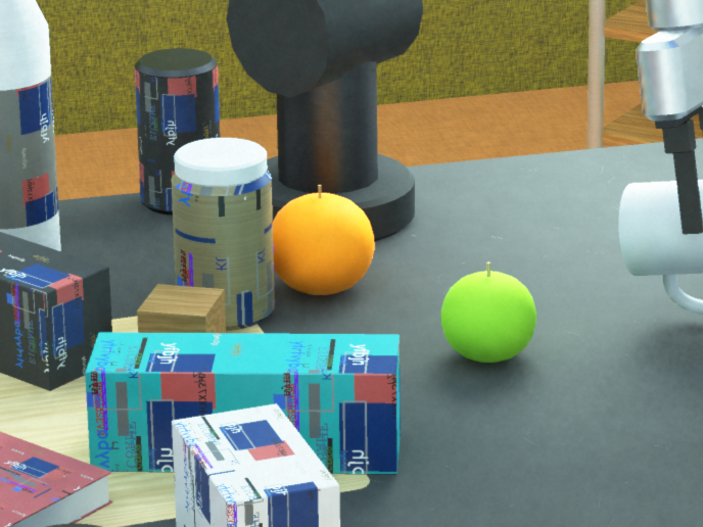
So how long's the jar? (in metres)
~0.13 m.
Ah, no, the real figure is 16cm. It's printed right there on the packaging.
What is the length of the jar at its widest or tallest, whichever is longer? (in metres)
0.16 m.
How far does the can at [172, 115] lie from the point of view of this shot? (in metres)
~2.73 m.
